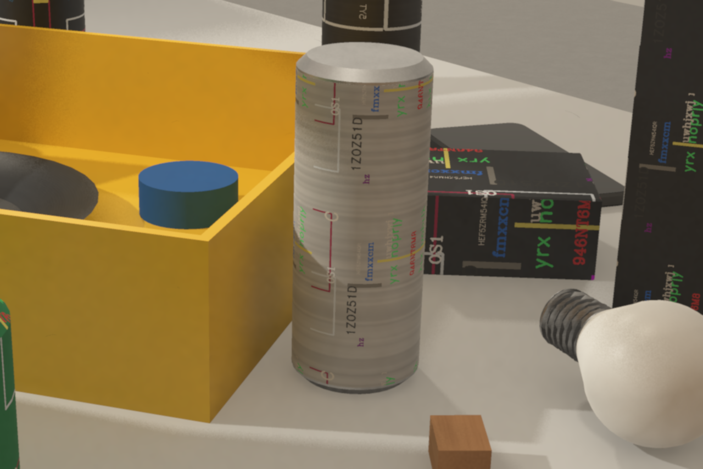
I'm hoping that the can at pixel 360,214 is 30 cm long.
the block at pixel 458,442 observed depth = 49 cm
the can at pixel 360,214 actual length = 14 cm
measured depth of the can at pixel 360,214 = 52 cm
